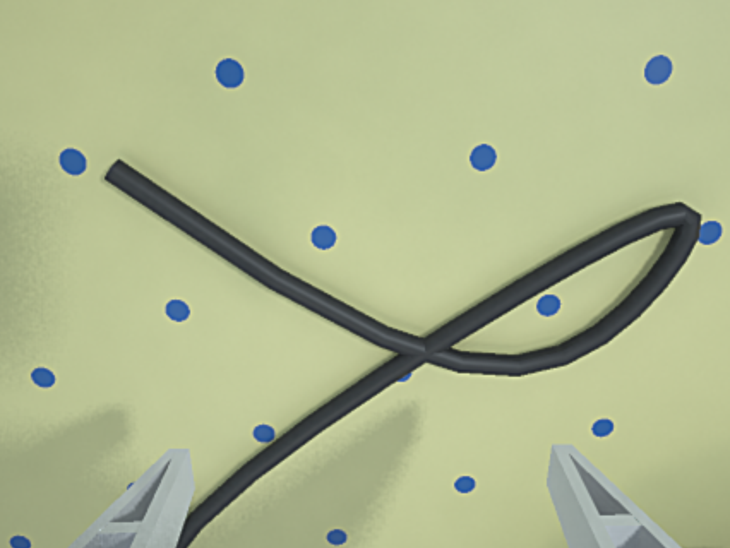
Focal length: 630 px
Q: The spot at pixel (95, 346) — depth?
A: 15.3 cm
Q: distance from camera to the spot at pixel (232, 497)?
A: 16.2 cm
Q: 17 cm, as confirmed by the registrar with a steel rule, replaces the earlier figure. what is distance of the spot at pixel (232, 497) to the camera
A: 17 cm
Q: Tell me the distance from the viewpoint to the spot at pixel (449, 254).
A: 15.1 cm
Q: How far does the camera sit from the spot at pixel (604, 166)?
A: 14.3 cm
